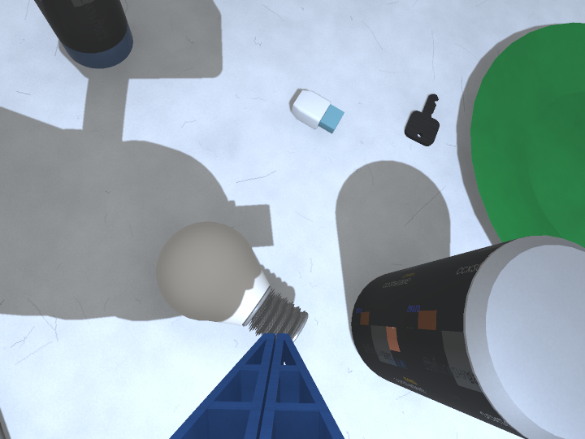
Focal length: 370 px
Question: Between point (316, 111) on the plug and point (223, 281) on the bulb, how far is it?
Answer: 132 mm

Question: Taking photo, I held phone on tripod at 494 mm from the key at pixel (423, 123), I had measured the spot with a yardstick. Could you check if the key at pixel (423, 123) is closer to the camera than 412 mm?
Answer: Nope

